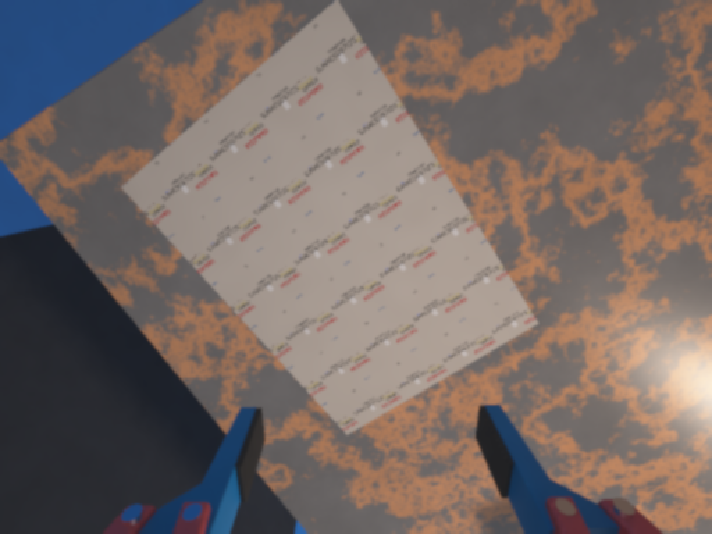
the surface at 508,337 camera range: 0.311 m.
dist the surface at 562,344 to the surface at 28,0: 1.253 m.
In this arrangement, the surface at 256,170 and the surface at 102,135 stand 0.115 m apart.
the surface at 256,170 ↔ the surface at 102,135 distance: 0.115 m.
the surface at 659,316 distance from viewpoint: 0.304 m.
